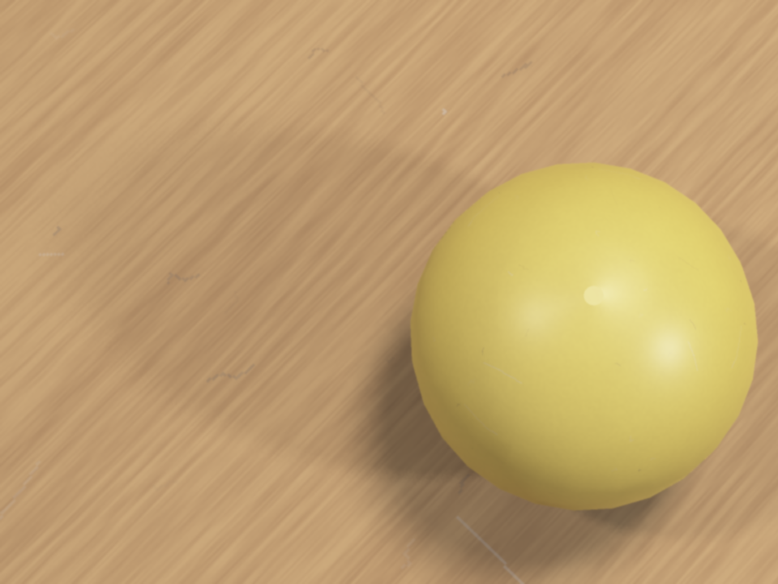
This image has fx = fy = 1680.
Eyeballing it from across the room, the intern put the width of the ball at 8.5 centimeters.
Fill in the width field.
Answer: 6.4 centimeters
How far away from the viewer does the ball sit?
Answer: 29.2 centimeters
